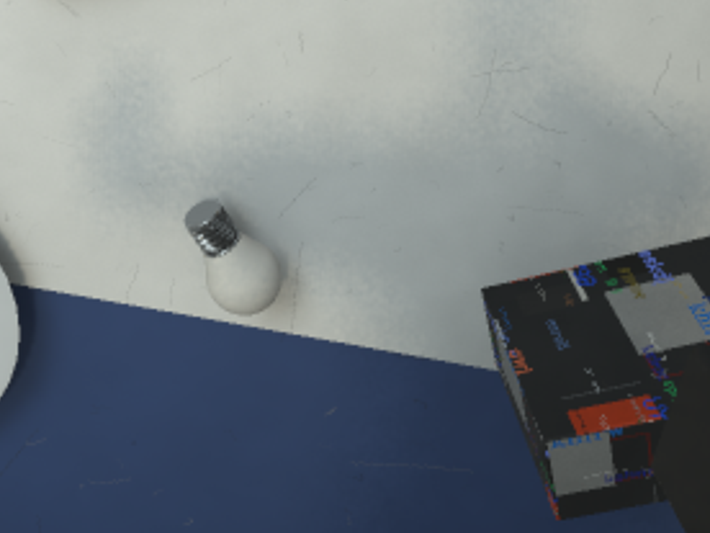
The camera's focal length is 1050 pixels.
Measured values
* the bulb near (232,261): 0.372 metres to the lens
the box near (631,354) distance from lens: 0.384 metres
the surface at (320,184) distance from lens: 0.385 metres
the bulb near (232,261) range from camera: 0.372 metres
